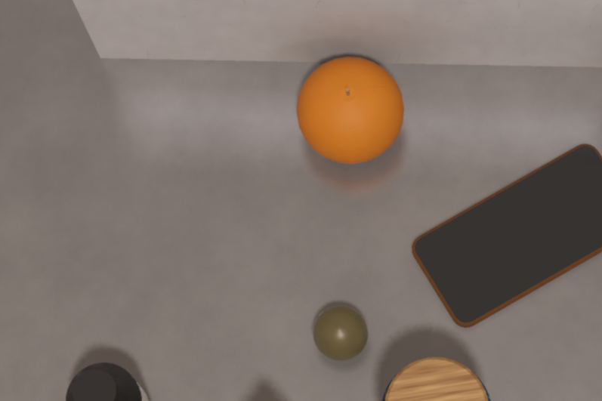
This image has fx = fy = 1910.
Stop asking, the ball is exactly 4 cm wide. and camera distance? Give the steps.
Real size ~ 4.0 cm (from the question)
Endpoints: (313, 333), (368, 333)
Size in the image = 368 - 313 = 55 px
Depth = focal length * real size / size in the image = 1910 * 4.0 / 55 = 138.9 cm
